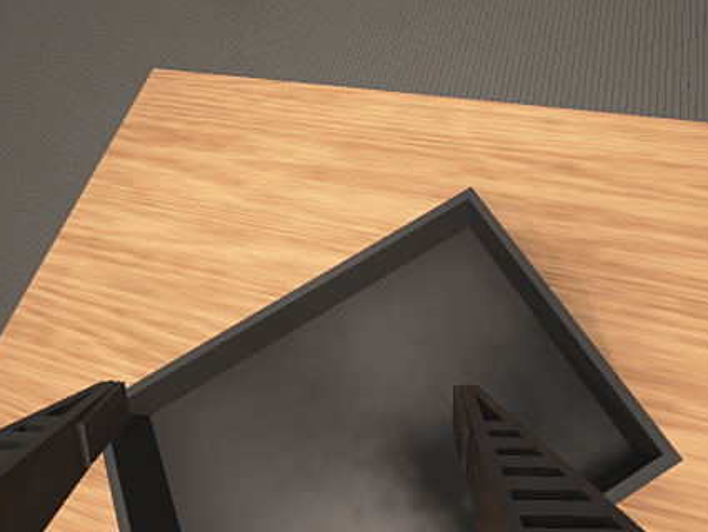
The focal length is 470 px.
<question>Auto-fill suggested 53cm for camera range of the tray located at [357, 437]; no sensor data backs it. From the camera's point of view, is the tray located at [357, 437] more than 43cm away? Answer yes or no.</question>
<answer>no</answer>
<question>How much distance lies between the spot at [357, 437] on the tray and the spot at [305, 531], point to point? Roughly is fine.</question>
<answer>5cm</answer>
